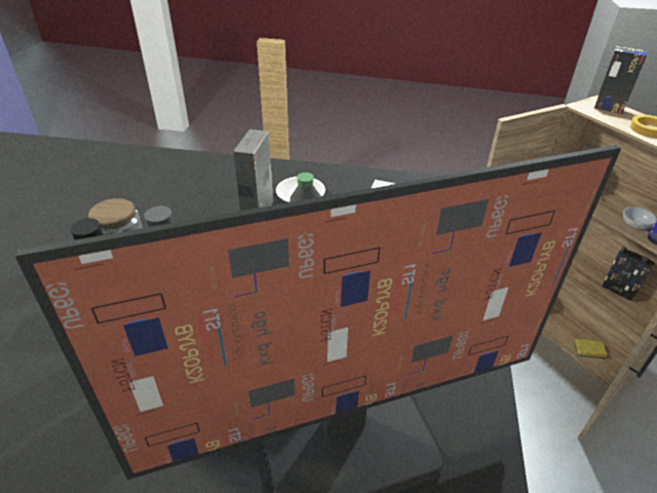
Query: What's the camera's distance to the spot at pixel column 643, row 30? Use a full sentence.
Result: Seen from the camera, the spot at pixel column 643, row 30 lies at a depth of 1652 mm.
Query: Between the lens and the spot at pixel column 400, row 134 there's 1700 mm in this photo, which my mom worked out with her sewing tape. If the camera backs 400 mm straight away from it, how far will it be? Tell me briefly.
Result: It works out to 2100 mm.
